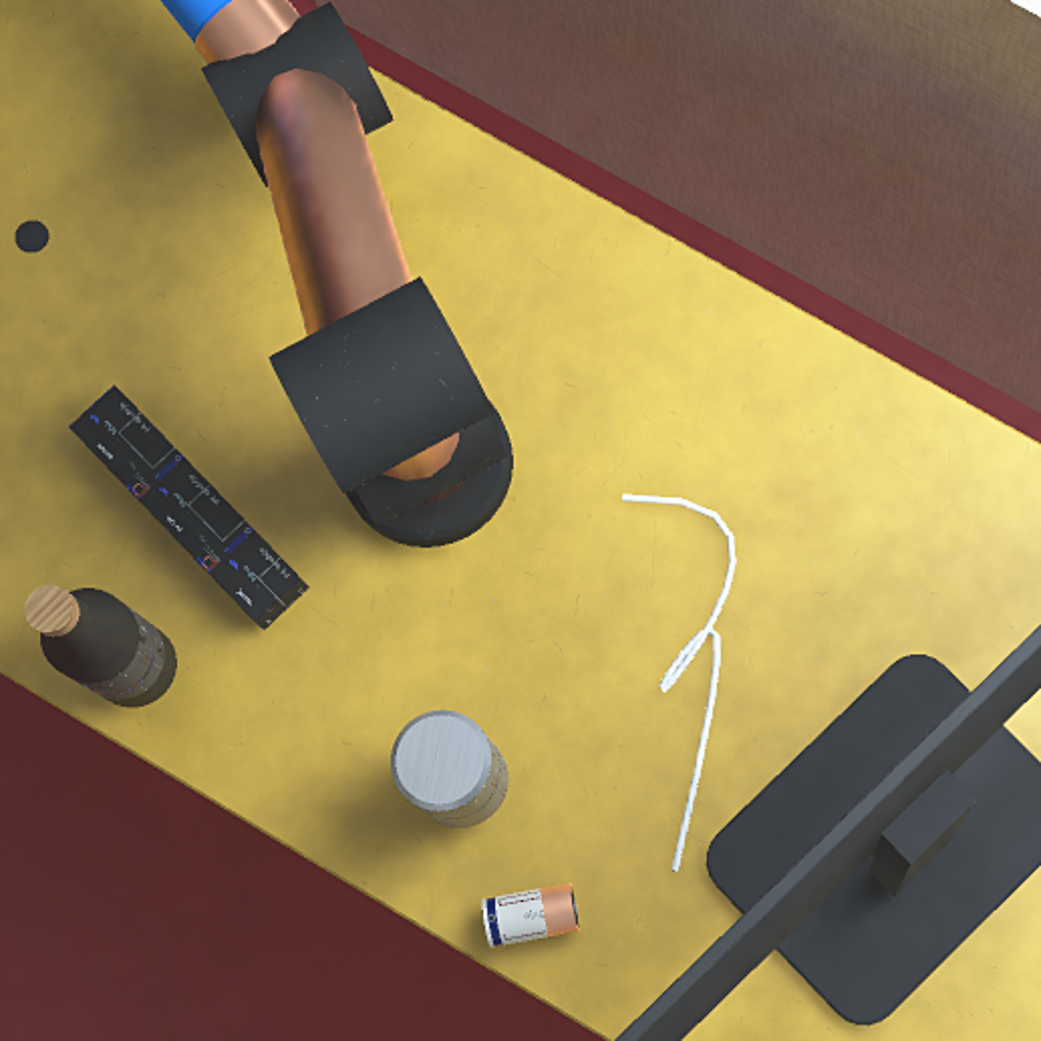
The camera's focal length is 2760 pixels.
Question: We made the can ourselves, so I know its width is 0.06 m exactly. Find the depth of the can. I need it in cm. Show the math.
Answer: True size: about 6.0 cm (given)
Endpoints: (414, 804), (484, 735)
Apparent size = sqrt((484 - 414)^2 + (804 - 735)^2) = 98 px
Distance from the camera = focal length * true size / apparent size = 2760 * 6.0 / 98 = 169.0 cm
